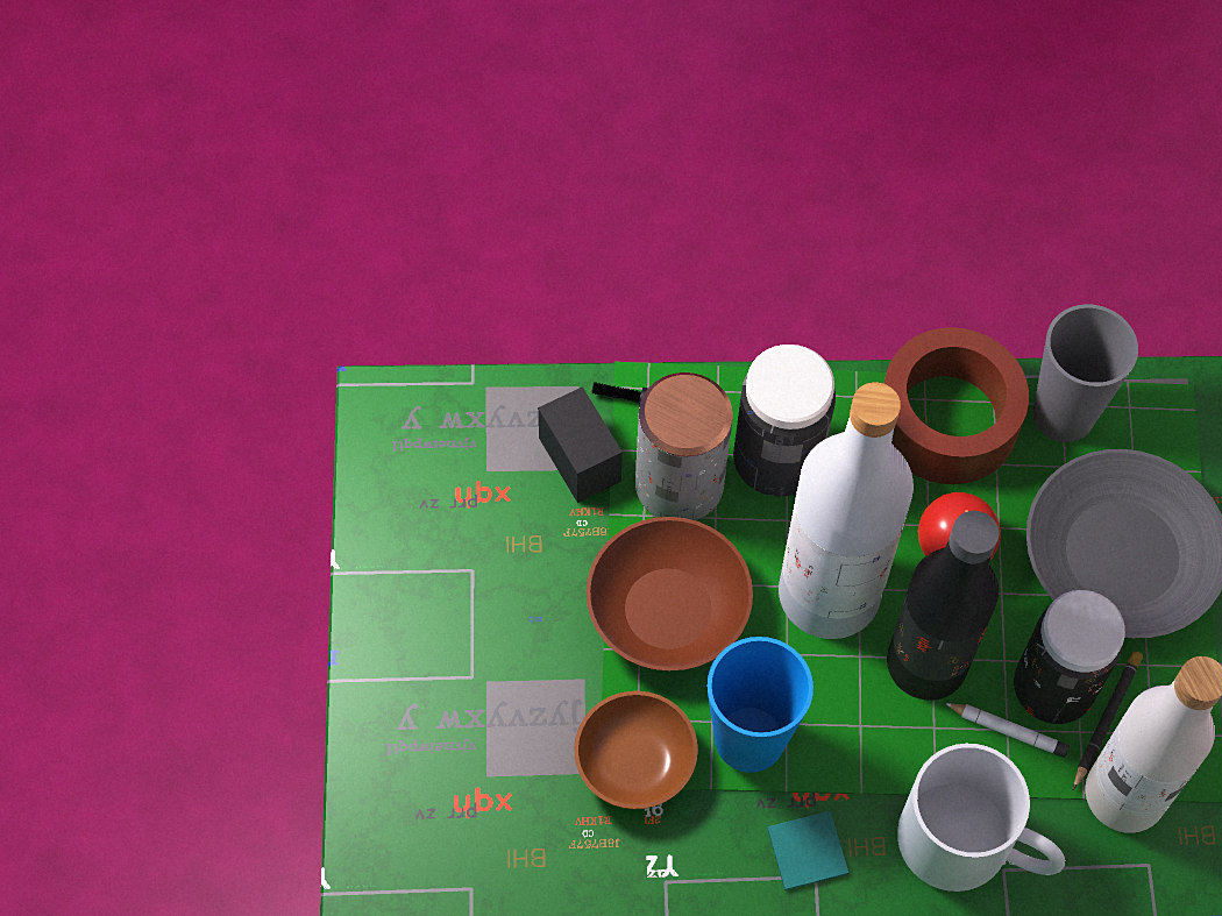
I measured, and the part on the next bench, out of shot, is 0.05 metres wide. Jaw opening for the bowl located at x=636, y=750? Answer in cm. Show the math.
Distance: about 163.3 cm
Endpoints: (593, 792), (678, 707)
Apparent size = sqrt((678 - 593)^2 + (792 - 707)^2) = 120 px
Focal length: about 2330 px
Physical size = distance * apparent size / focal length = 163.3 * 120 / 2330 = 8.4 cm
